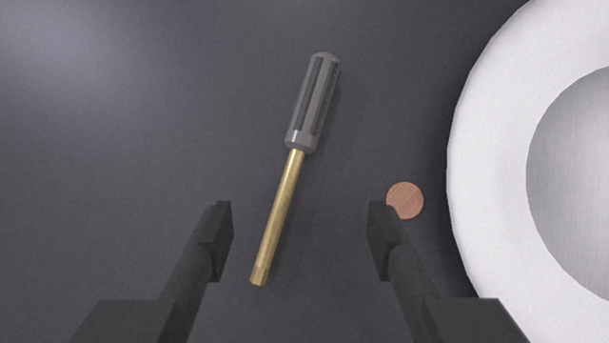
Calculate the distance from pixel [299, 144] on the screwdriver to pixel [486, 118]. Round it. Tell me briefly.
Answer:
I get 11 cm.
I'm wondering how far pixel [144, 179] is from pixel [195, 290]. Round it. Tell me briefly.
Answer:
Around 12 cm, point to point.
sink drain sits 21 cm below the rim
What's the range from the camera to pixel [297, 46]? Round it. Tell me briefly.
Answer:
Pixel [297, 46] sits about 20 cm away.
